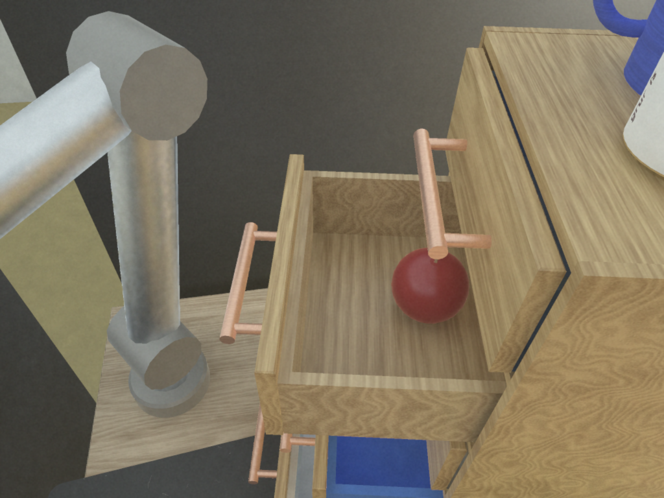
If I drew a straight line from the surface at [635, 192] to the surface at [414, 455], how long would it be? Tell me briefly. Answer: Between the surface at [635, 192] and the surface at [414, 455], the distance is 15.4 inches.
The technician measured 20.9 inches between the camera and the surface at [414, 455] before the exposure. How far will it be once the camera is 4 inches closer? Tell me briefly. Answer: That comes to 16.9 inches.
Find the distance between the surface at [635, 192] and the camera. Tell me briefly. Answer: The surface at [635, 192] has a depth from the camera of 9.1 inches.
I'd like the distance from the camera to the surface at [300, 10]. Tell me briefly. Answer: The z-distance from the camera to the surface at [300, 10] is 23.8 inches.
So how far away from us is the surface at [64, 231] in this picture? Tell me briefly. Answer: Along the camera's viewing axis, the surface at [64, 231] is 76 inches out.
